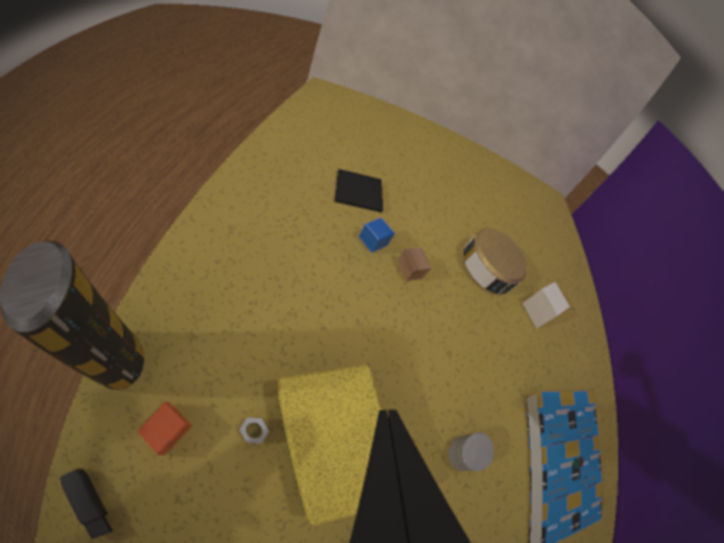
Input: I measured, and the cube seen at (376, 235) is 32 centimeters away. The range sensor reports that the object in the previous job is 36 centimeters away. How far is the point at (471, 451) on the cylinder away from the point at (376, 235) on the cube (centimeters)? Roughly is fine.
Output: 23 centimeters.
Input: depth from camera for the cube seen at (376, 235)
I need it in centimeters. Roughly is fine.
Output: 32 centimeters.
